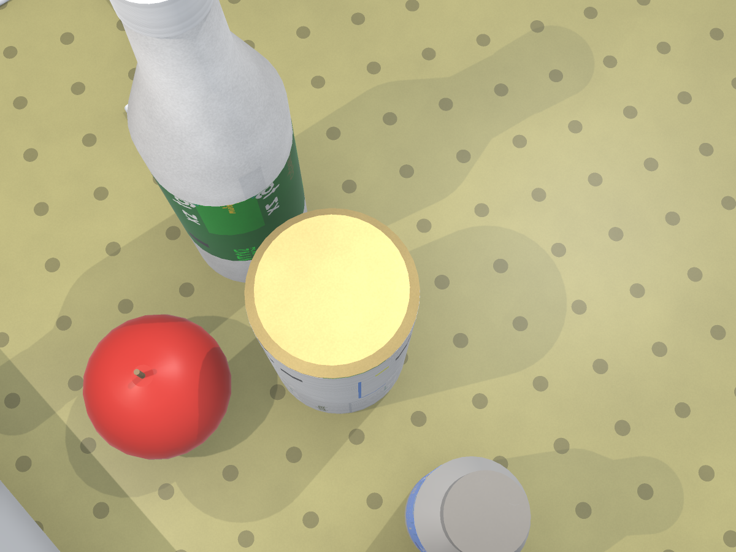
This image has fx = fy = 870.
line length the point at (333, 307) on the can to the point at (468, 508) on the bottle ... 8.6 cm
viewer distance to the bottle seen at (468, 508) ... 30.1 cm
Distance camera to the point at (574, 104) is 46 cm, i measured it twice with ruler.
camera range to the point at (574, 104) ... 46 cm
